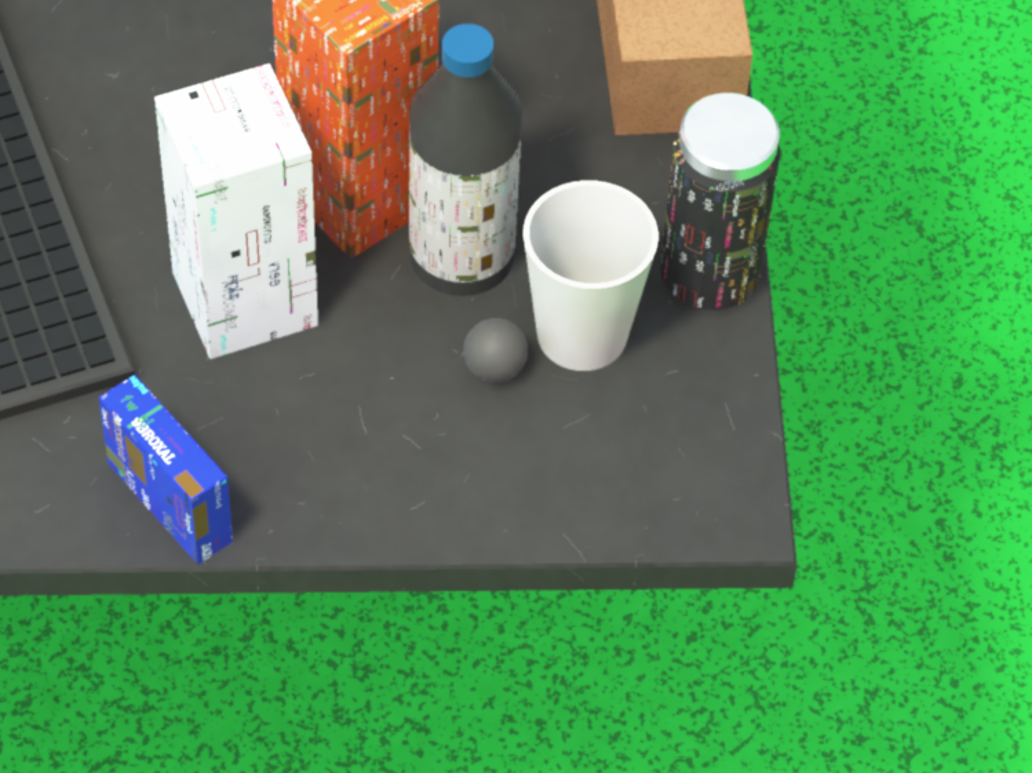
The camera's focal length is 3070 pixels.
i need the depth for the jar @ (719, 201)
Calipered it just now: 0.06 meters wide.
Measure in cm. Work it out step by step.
True size ≈ 6.0 cm (given)
Edge pixels: (669, 195), (770, 207)
Size in the image = √((770 − 669)² + (207 − 195)²) = 102 px
Distance from the camera = focal length × true size ÷ size in the image = 3070 × 6.0 ÷ 102 = 180.6 cm
